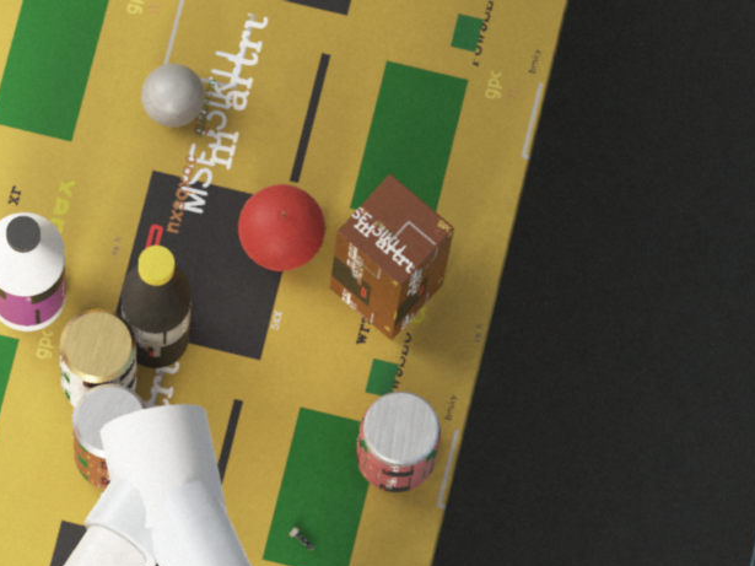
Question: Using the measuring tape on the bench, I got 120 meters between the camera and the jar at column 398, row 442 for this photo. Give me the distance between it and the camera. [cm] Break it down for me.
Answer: 120 meters can't be right, so I'll go by the picture.
Actual size ≈ 7.0 cm
Edge pixels: (358, 433), (437, 450)
Apparent size = √((437 - 358)² + (450 - 433)²) = 81 px
Focal length ≈ 5200 px
Distance from the camera = focal length · actual size / apparent size = 5200 · 7.0 / 81 = 449.4 cm
